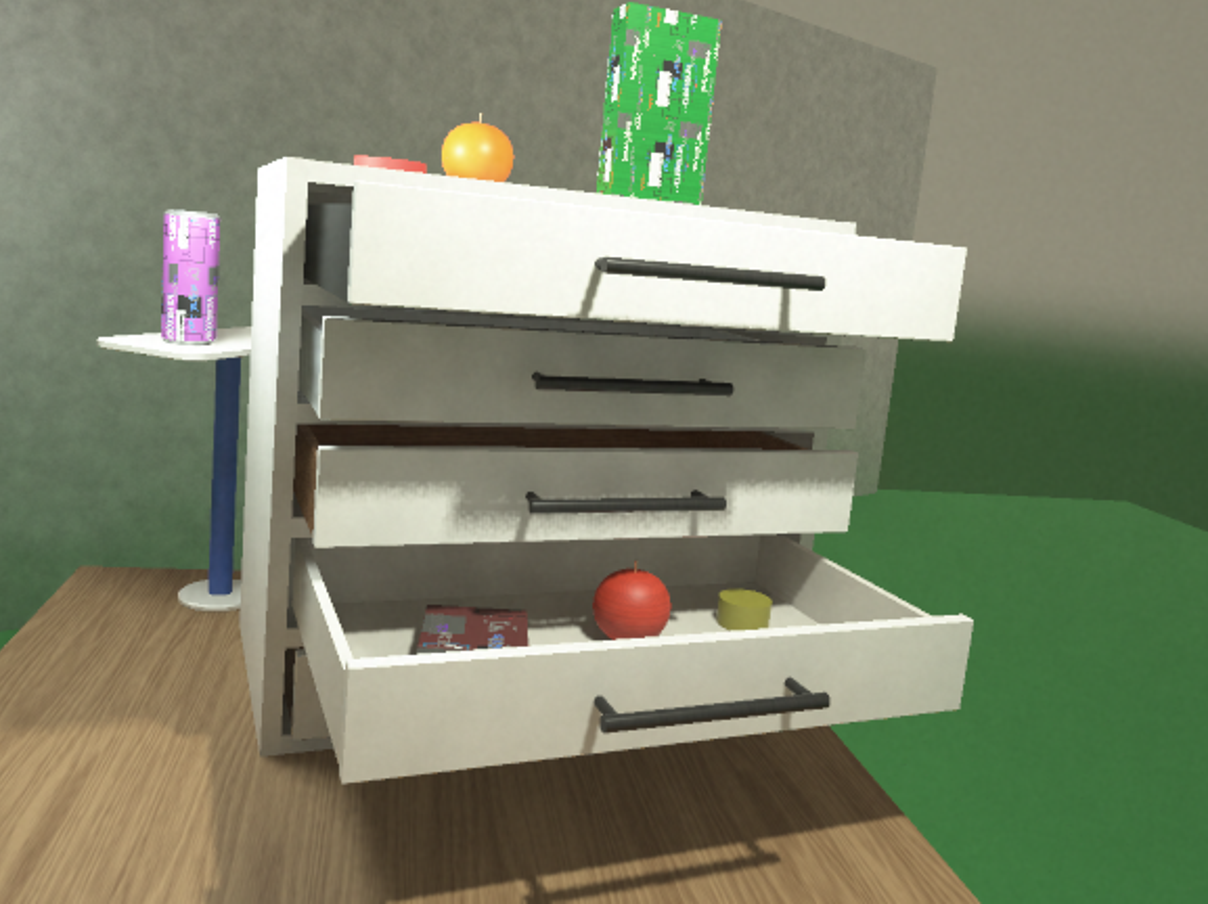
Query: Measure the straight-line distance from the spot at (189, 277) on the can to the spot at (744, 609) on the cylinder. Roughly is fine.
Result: About 0.63 m.
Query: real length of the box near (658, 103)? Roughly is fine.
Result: About 0.16 m.
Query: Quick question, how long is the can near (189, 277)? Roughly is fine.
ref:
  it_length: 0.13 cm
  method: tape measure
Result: Roughly 0.13 m. The 0.13 cm figure must have the wrong number or unit.
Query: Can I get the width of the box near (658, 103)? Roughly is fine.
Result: About 0.1 m.
